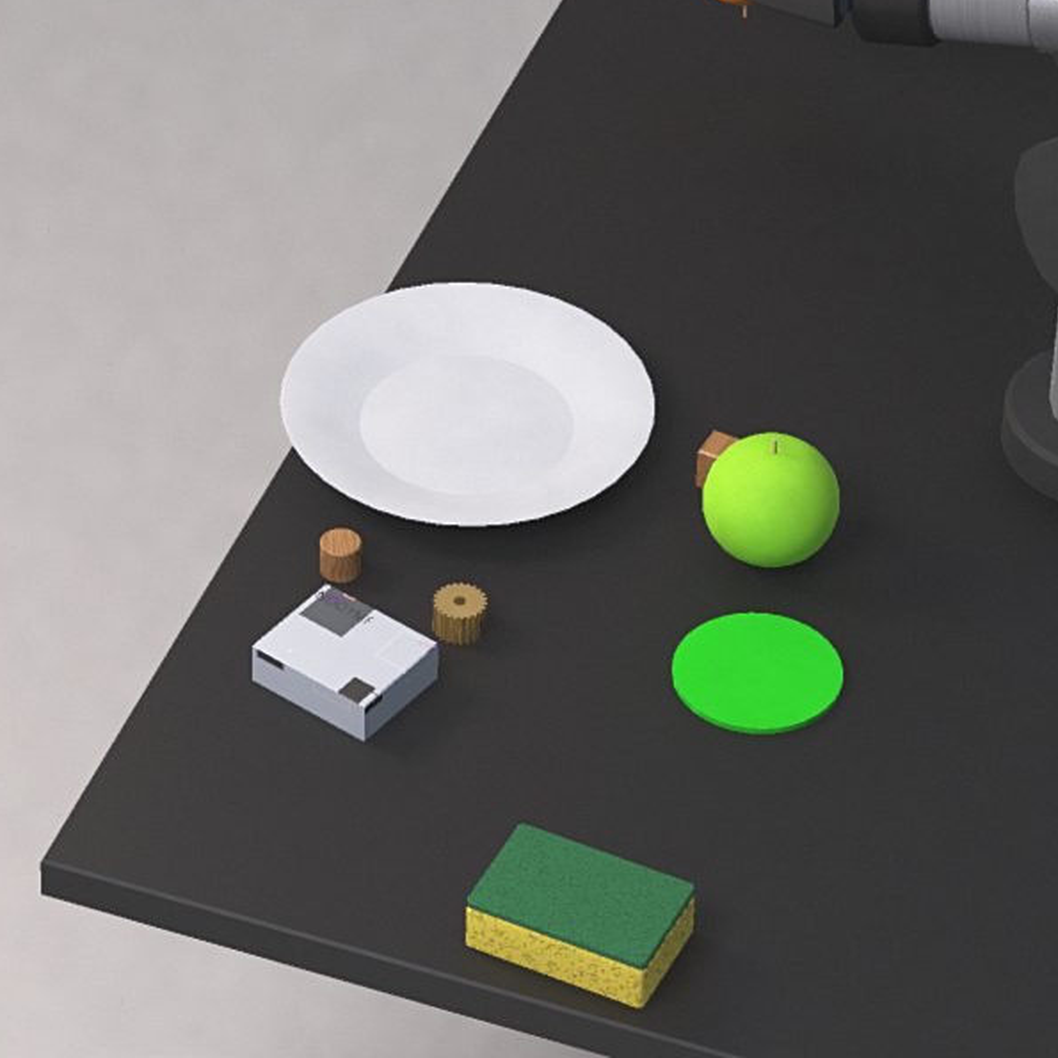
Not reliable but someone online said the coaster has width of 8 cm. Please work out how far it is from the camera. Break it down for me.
Actual span ≈ 10.1 cm
Edges: (673, 673), (841, 673)
Span in the image = 841 - 673 = 168 px
Focal length ≈ 6370 px
Depth = focal length · actual span / span in the image = 6370 · 10.1 / 168 = 383.0 cm
